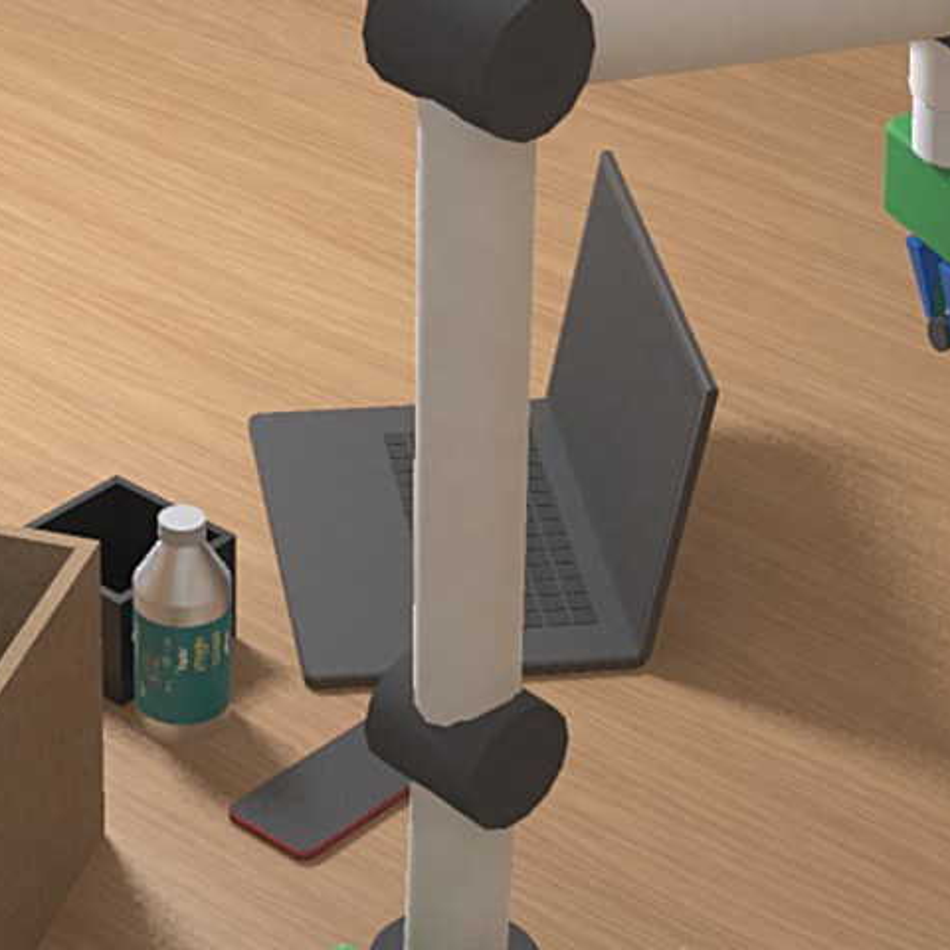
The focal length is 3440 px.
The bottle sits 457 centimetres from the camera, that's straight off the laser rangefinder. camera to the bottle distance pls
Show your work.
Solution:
Depth = 457.0 cm (given)
There's nothing to calculate: the depth is 457.0 cm.
